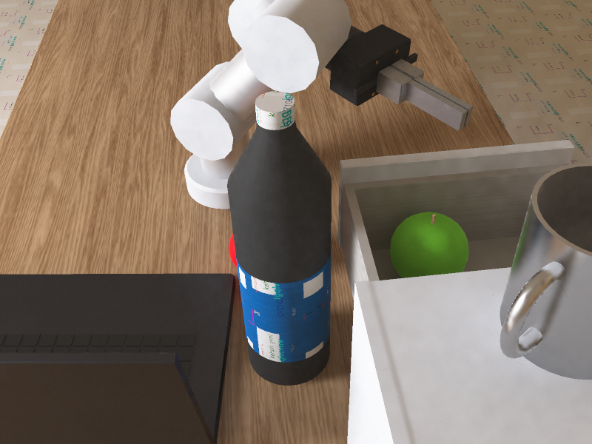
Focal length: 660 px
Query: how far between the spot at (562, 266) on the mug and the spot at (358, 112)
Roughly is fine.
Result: Just about 73 centimeters.
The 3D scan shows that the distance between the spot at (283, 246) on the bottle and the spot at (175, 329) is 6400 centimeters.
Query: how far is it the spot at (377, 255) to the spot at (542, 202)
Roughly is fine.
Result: Roughly 25 centimeters.
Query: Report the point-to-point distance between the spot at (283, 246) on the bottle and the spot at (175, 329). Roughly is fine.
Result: That 6400 centimeters doesn't fit this picture. I'd estimate 24 centimeters.
